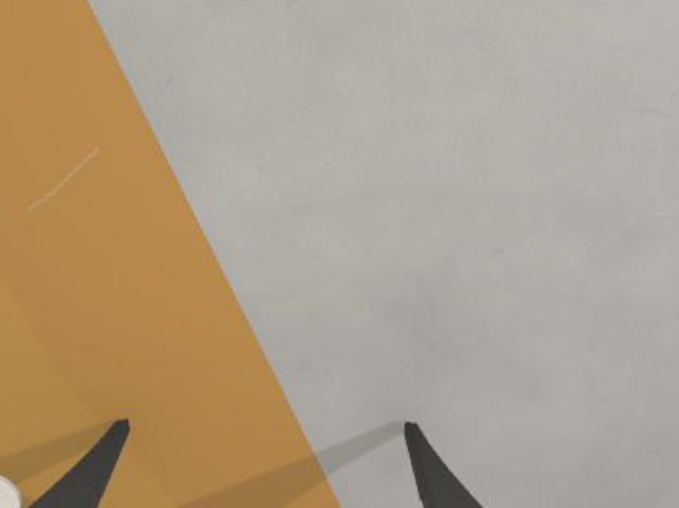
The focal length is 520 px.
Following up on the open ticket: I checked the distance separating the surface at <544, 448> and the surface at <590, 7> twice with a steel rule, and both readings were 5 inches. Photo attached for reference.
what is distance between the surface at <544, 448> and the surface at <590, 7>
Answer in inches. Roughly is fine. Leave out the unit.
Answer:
5
